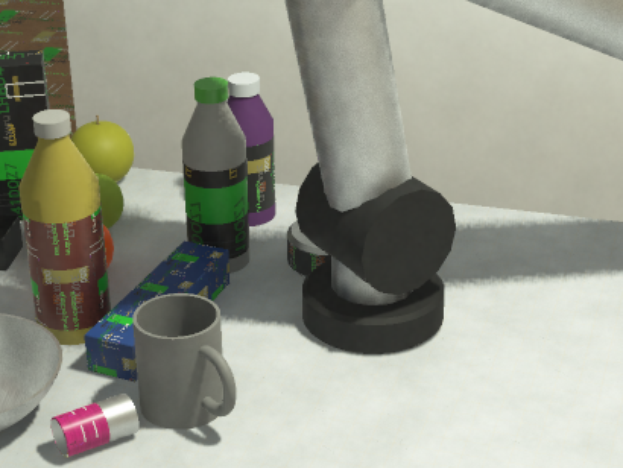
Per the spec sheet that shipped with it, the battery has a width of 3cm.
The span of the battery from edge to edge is 3cm.
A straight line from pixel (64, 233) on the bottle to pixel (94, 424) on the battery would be 17cm long.
